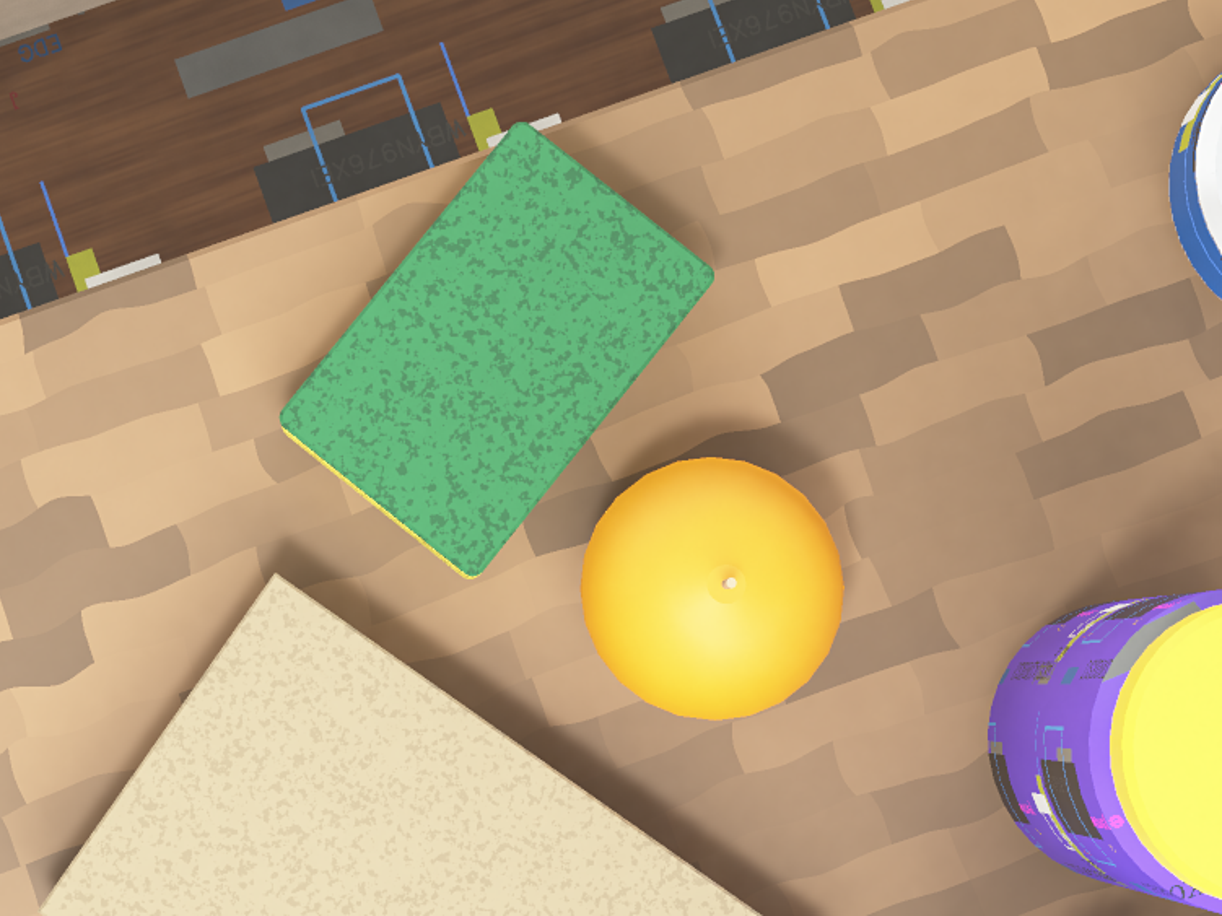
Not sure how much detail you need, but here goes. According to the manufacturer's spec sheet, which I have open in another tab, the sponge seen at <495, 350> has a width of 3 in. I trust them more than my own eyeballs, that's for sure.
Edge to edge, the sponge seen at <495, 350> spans 3 in.
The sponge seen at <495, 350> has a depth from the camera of 33 in.
